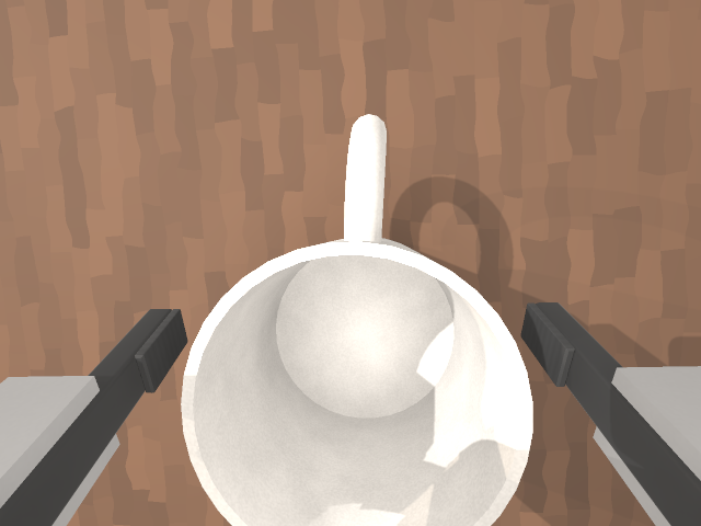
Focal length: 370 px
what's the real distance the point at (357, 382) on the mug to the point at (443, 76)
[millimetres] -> ~133 mm
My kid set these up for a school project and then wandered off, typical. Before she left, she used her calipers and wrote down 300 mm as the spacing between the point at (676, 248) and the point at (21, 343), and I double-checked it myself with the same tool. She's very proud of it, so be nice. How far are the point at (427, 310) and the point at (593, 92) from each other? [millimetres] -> ~112 mm
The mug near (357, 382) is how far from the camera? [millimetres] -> ~166 mm
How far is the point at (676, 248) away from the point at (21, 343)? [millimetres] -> 300 mm
